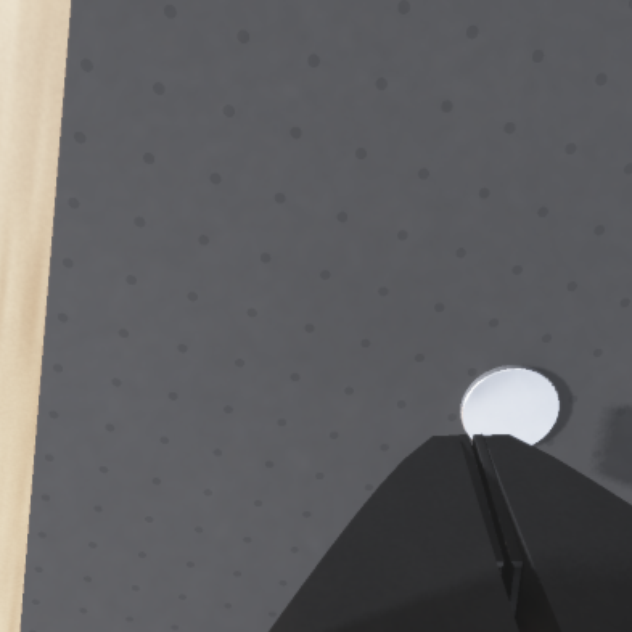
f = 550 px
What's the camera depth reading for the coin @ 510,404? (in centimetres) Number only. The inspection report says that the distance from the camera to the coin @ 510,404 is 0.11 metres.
11

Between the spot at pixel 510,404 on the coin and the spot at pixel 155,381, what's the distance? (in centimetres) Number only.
7.3

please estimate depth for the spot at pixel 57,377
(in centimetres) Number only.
11.6

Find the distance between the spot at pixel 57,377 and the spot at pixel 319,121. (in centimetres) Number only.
7.3

